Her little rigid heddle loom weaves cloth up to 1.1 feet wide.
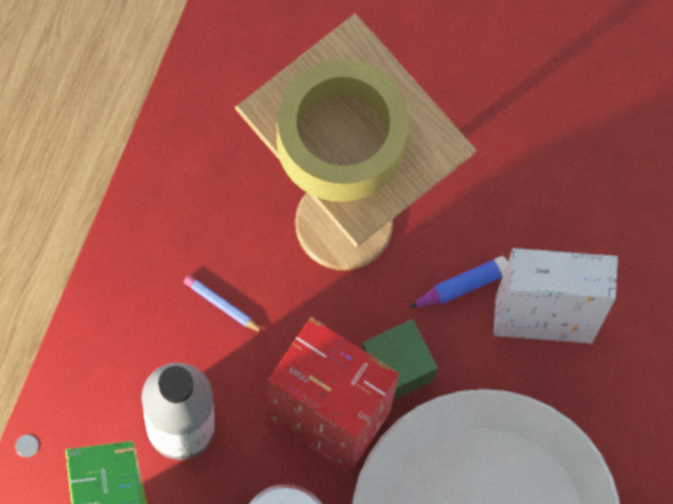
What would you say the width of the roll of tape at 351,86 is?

0.3 feet, roughly.

